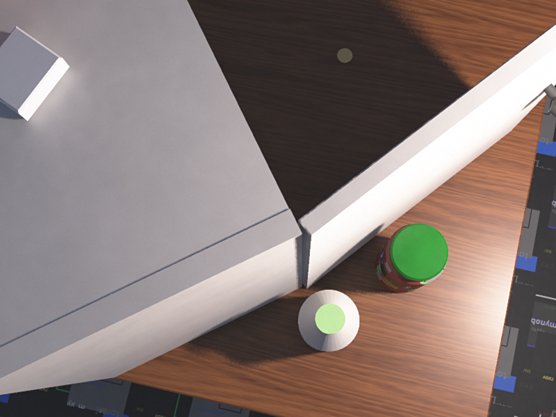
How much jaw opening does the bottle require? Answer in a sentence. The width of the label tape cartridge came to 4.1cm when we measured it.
The bottle has a width of 6.3cm.
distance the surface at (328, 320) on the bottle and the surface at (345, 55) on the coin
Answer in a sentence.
From the surface at (328, 320) on the bottle to the surface at (345, 55) on the coin it is 36.4cm.
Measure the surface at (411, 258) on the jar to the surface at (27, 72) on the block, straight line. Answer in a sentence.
Measured in 3D, the distance from the surface at (411, 258) on the jar to the surface at (27, 72) on the block is 44.5cm.
